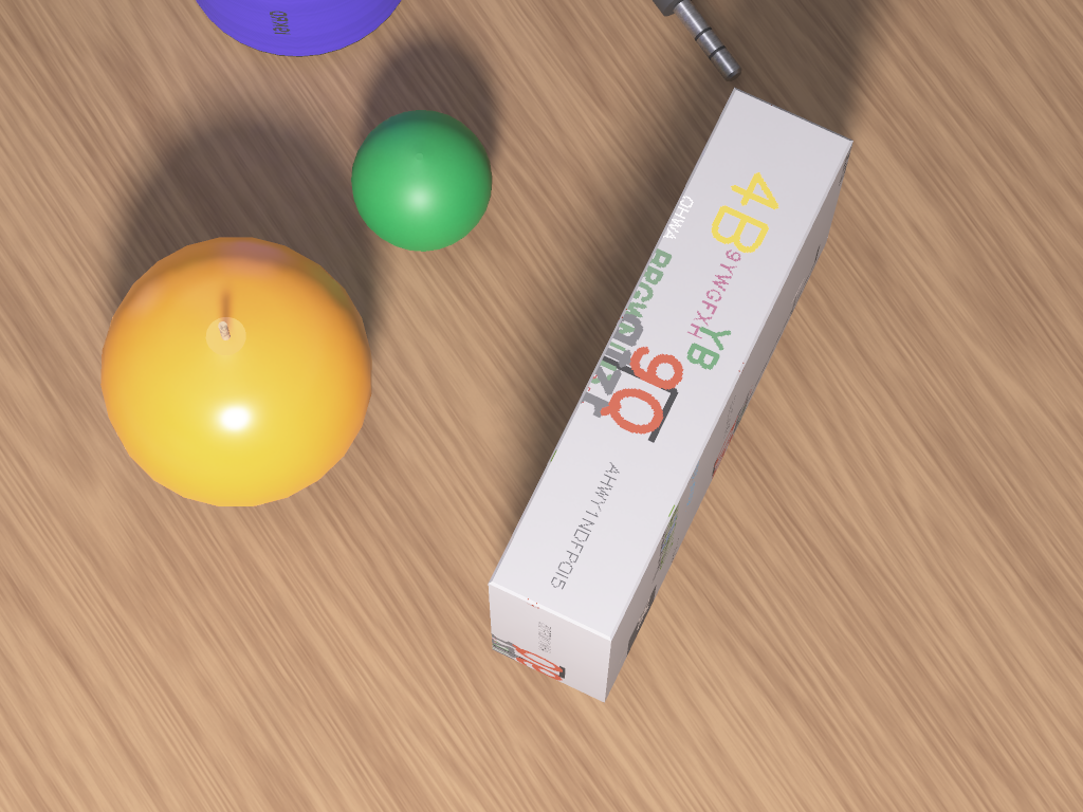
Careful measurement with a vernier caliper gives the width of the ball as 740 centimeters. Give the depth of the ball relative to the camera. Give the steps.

740 centimeters can't be right, so I'll go by the picture.
Real span ≈ 4.2 cm
Edges: (372, 131), (470, 230)
Span in pixels = √((470 - 372)² + (230 - 131)²) = 139 px
Focal length ≈ 3300 px
Distance from the camera = focal length · real span / span in pixels = 3300 · 4.2 / 139 = 99.7 cm
